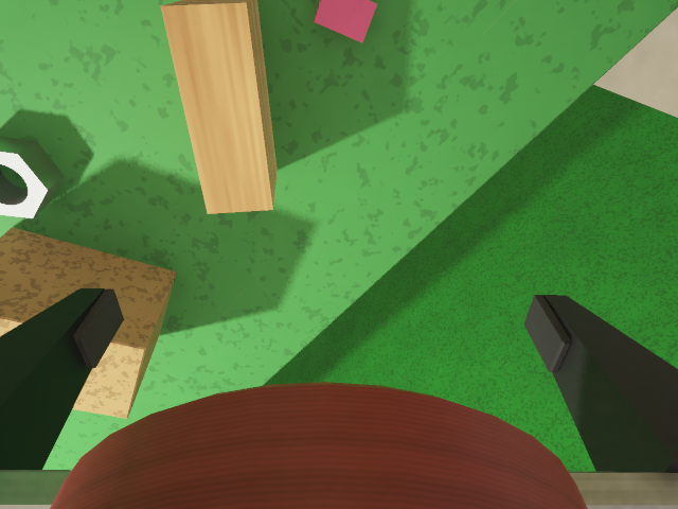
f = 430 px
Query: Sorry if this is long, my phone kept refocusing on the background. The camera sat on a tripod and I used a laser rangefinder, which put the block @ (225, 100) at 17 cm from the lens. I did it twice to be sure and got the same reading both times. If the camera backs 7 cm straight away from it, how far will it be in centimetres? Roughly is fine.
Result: 24 cm
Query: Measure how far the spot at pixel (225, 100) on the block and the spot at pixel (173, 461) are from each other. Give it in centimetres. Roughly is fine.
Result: 16 cm
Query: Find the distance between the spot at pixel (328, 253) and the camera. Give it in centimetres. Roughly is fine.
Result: 27 cm
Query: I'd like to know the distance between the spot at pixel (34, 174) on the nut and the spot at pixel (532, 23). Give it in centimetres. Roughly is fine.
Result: 25 cm
